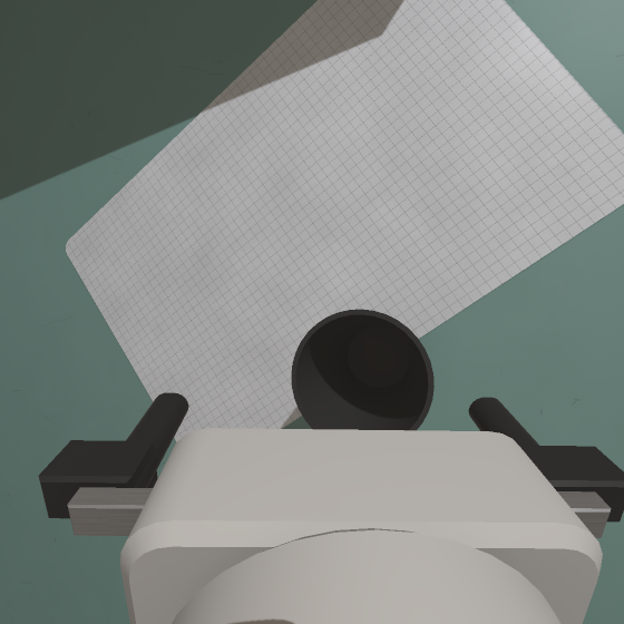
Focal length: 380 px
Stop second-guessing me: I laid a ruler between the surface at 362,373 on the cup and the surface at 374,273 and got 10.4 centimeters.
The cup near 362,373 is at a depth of 39.2 centimeters.
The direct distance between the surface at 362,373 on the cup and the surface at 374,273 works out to 10.4 centimeters.
